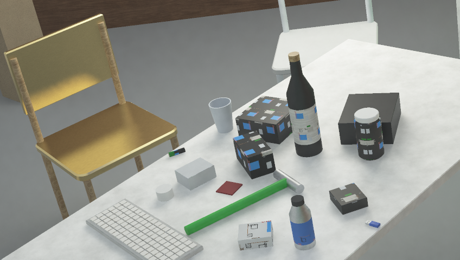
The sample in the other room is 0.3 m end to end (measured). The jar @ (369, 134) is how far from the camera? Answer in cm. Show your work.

Actual size ≈ 14.2 cm
Edge pixels: (365, 107), (372, 160)
Size in pixels = √((372 − 365)² + (160 − 107)²) = 53 px
Focal length ≈ 850 px
Depth = focal length × actual size ÷ size in pixels = 850 × 14.2 ÷ 53 = 227.7 cm
